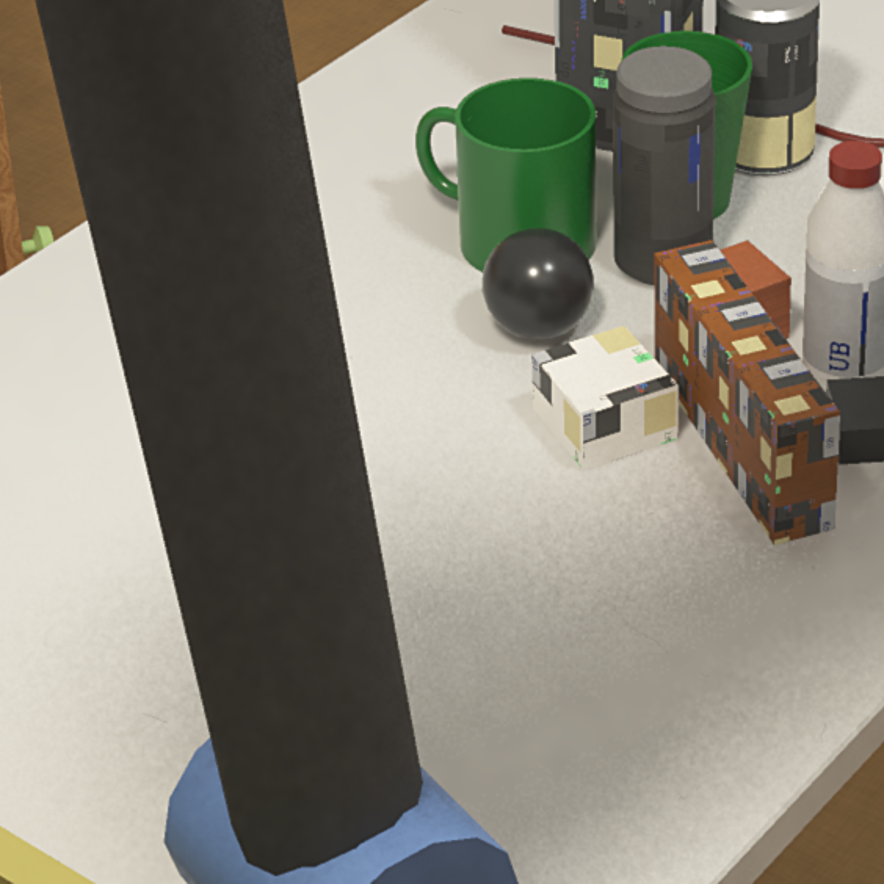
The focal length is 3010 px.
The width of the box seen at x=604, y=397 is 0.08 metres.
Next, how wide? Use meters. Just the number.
0.08
